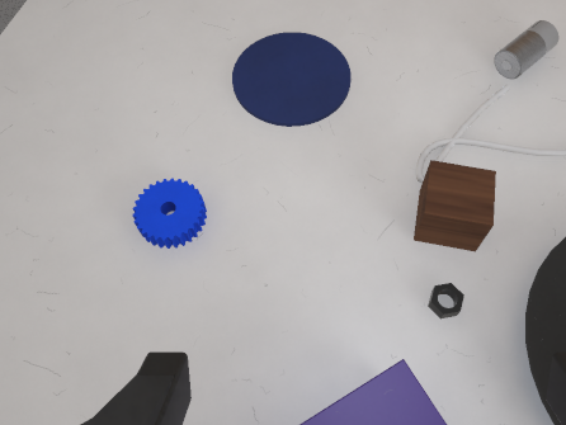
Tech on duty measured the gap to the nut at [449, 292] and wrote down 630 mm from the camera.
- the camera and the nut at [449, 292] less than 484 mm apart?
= no
